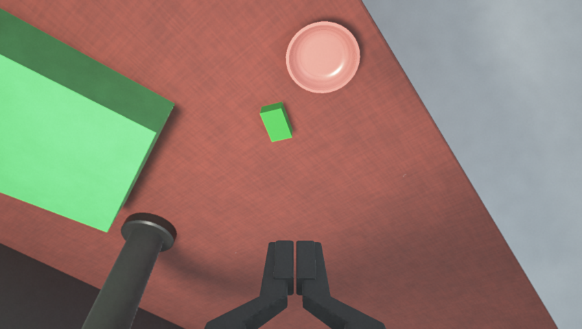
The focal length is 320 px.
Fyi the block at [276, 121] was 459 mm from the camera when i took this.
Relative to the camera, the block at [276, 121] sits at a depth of 459 mm.
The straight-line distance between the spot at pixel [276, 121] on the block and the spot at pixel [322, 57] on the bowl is 109 mm.
